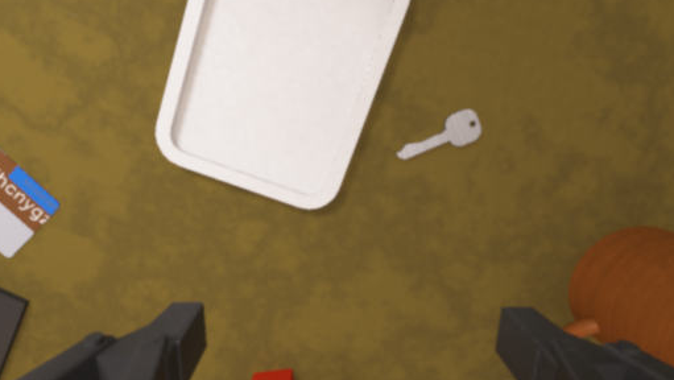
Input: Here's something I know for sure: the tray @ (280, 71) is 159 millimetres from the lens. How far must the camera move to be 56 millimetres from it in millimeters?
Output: 103 millimetres.
